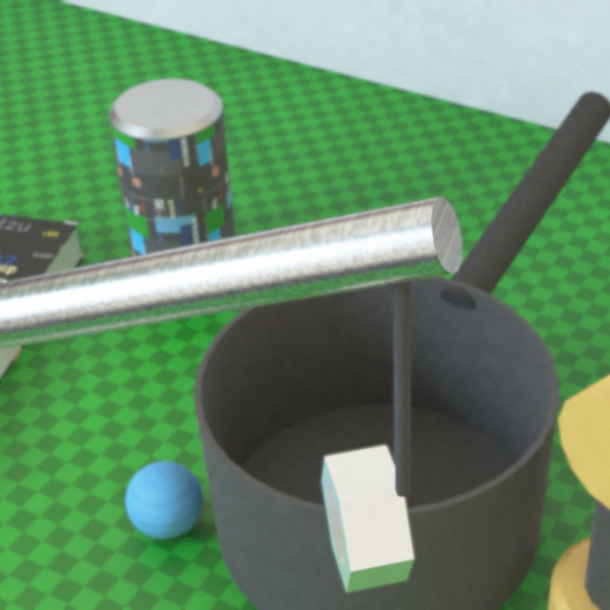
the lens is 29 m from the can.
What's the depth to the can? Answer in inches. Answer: 29 m can't be right. It looks like about 28.9 in.
